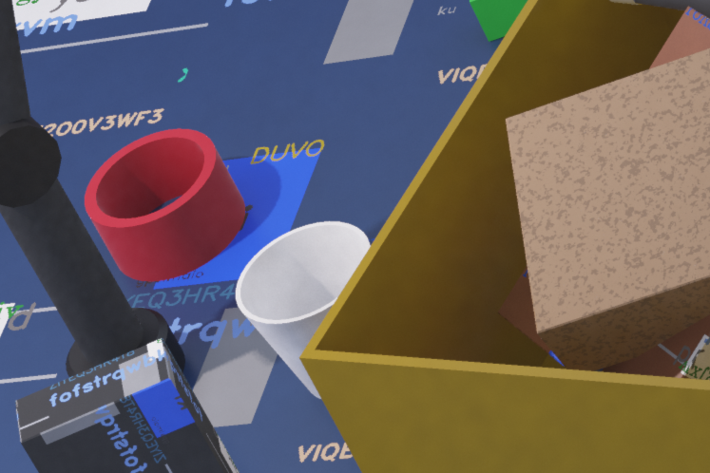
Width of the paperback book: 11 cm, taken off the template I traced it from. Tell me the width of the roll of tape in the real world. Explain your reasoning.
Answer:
Depth ≈ 281.2 cm
Edges: (104, 240), (227, 170)
Span in pixels = √((227 - 104)² + (240 - 170)²) = 142 px
Focal length ≈ 4410 px
Physical span = depth · span in pixels / focal length = 281.2 · 142 / 4410 = 9.1 cm
